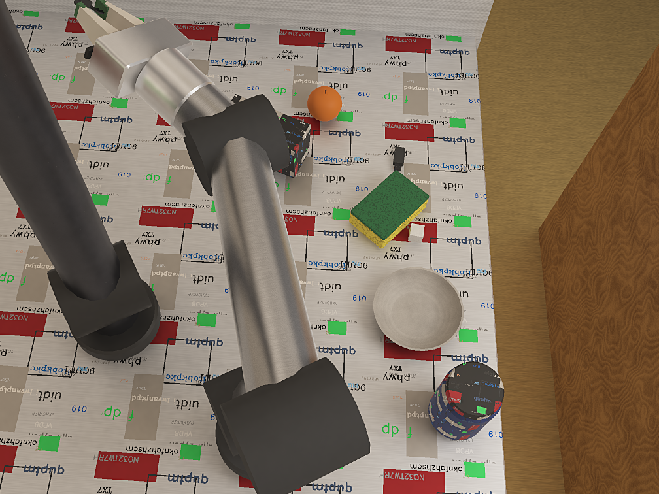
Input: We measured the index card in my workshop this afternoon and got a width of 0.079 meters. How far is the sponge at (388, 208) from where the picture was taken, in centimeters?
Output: 119
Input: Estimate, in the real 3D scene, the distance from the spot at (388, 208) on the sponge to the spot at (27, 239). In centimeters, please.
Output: 58
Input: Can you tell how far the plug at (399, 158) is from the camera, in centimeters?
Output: 126.7
